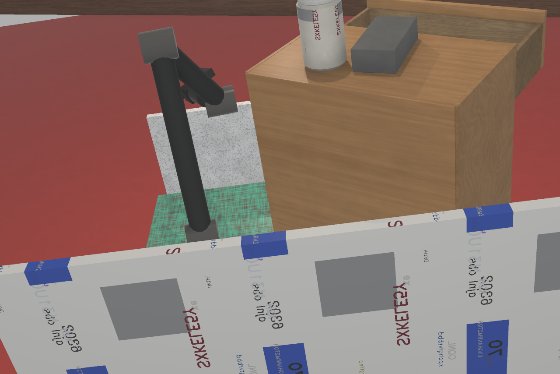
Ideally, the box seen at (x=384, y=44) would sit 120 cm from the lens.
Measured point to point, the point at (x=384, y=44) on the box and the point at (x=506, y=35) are 36 cm apart.
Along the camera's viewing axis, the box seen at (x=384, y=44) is 123 cm out.
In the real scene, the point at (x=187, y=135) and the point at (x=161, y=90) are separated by 11 cm, point to point.
